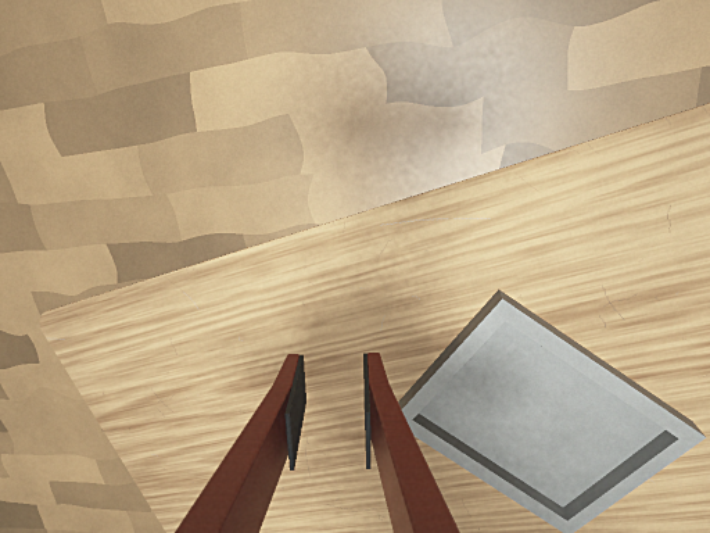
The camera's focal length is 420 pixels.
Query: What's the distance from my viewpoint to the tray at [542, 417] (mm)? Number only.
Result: 215
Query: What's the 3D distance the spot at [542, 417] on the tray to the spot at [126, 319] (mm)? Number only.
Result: 234
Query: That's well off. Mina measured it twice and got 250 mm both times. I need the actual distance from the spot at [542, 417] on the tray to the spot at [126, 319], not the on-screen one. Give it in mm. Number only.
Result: 250
